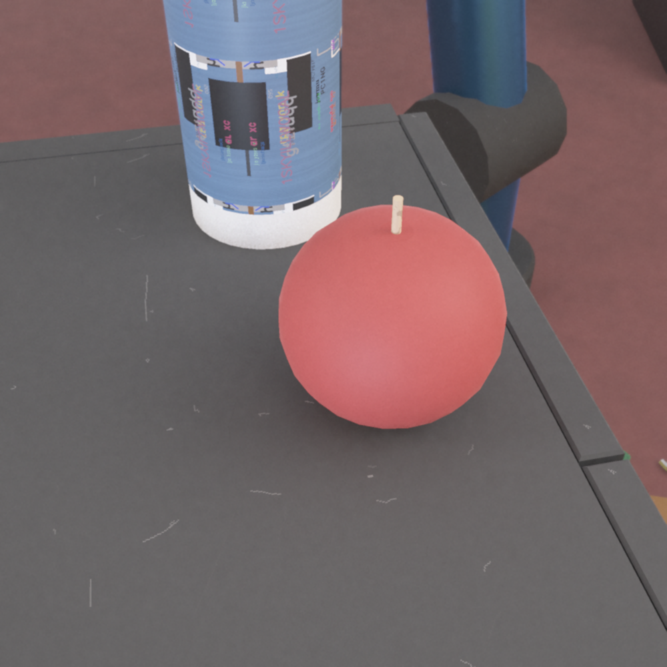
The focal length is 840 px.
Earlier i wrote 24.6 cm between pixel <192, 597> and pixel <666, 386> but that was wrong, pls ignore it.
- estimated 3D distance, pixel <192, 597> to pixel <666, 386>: 59.4 cm
